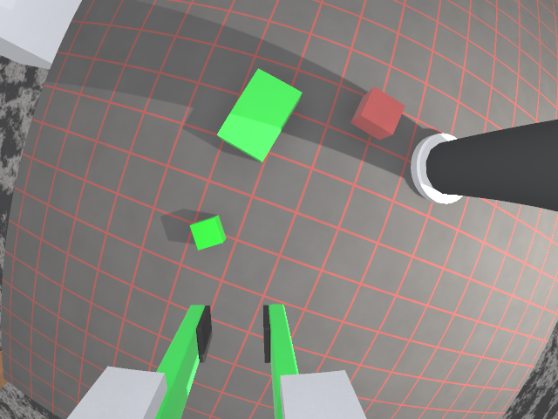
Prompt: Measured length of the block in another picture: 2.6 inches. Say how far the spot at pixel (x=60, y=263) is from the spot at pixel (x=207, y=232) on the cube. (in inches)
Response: 9.7

